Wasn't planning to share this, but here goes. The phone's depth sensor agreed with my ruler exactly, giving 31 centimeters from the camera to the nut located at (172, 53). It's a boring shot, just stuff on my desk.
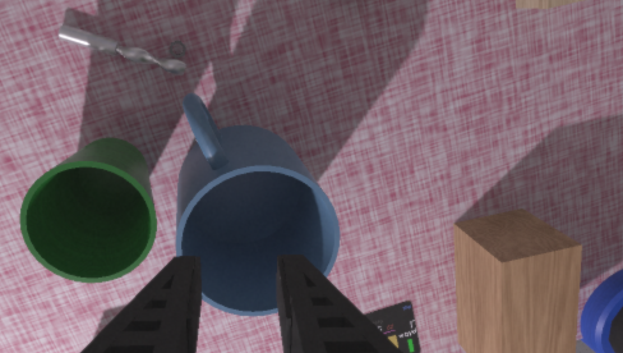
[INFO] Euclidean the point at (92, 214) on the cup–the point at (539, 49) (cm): 32
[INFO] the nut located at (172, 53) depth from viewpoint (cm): 31
